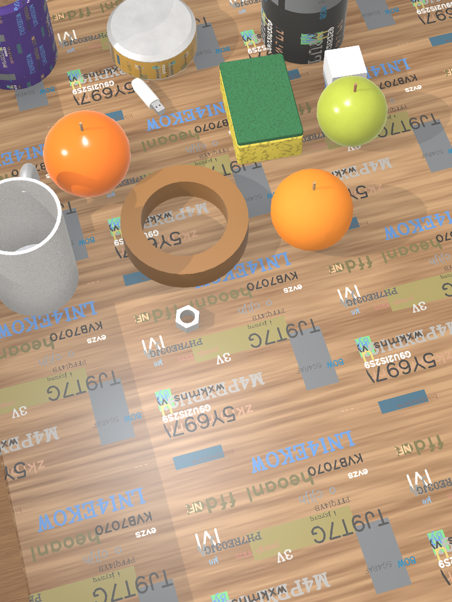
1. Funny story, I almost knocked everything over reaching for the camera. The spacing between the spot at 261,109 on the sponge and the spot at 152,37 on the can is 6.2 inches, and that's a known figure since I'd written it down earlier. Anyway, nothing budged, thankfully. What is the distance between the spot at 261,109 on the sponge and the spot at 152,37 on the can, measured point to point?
6.2 inches
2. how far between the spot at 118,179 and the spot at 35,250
~6.7 inches
